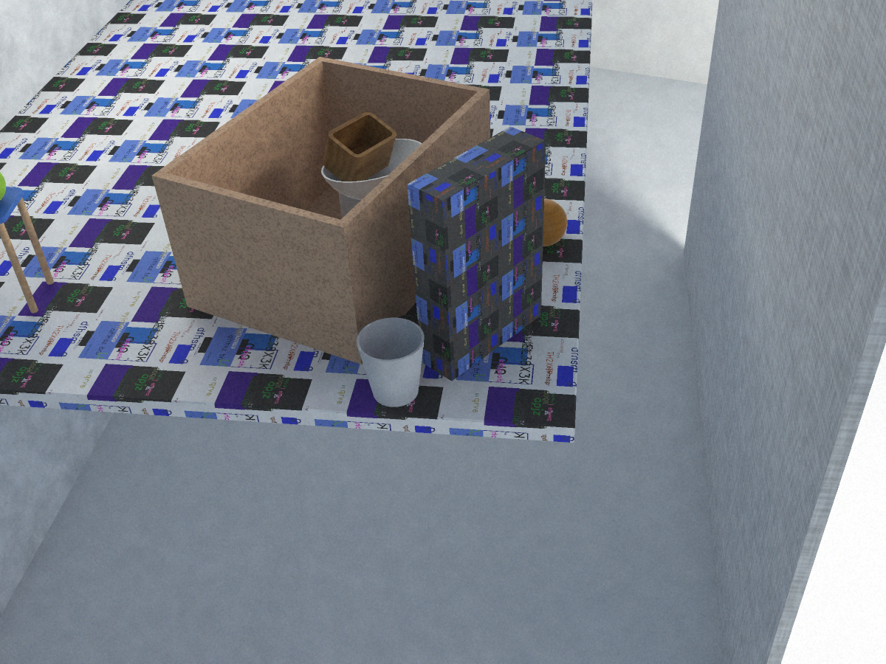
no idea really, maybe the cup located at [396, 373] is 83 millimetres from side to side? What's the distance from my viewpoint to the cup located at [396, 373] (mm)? 1187
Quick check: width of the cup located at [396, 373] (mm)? 74
